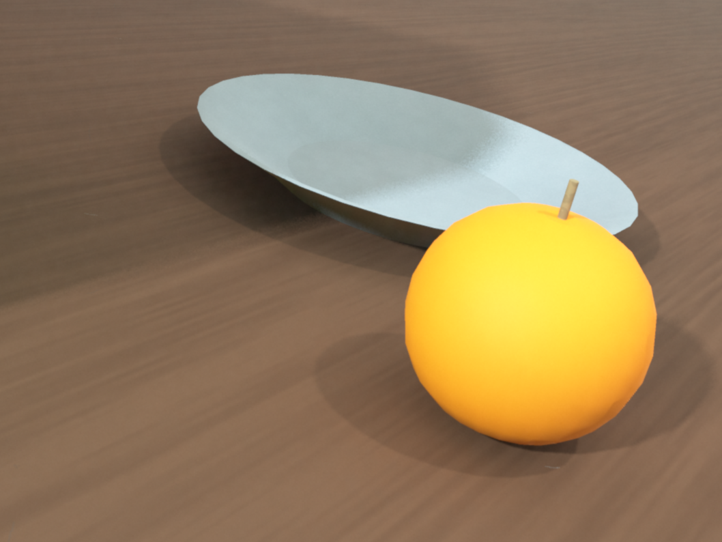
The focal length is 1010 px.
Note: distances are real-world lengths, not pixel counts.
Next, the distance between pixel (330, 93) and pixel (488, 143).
8 centimetres.
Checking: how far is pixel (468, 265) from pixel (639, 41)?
83 centimetres.
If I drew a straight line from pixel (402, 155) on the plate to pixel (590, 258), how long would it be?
23 centimetres.
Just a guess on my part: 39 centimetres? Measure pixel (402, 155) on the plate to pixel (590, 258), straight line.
23 centimetres.
